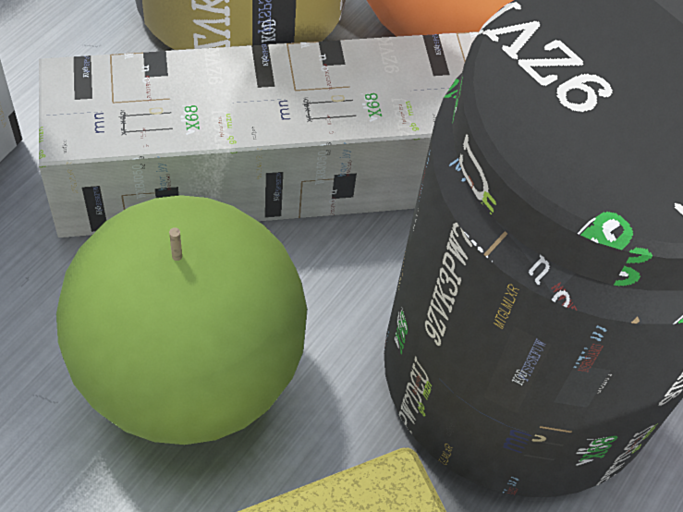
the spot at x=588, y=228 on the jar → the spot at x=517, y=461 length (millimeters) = 92
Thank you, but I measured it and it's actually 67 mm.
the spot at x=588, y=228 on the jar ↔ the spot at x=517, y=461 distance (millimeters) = 67
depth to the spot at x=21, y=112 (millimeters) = 254
